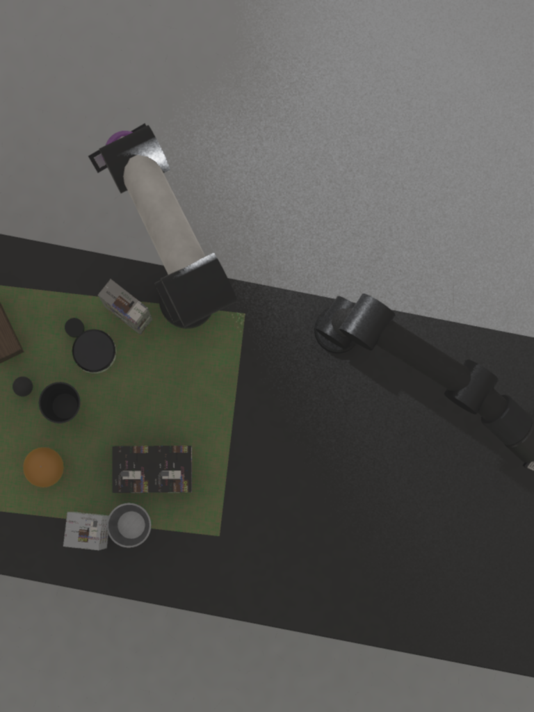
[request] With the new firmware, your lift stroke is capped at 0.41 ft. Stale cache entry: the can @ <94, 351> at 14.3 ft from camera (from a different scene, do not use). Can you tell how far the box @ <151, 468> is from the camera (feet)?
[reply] 10.2 ft.
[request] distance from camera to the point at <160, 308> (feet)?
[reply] 10.4 ft.
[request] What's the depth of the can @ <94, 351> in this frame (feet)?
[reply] 10.4 ft.
